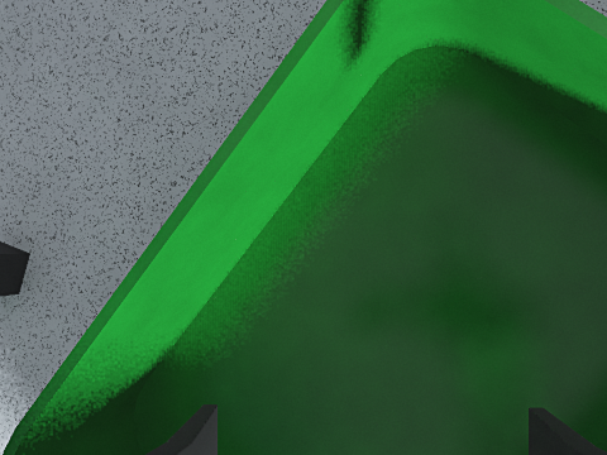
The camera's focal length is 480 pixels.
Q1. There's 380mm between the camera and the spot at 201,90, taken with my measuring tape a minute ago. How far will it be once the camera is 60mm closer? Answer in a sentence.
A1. Going by the figure you gave, it's 320mm.

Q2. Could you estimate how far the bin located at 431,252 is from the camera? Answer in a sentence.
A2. The camera sees the bin located at 431,252 at a depth of 319mm.

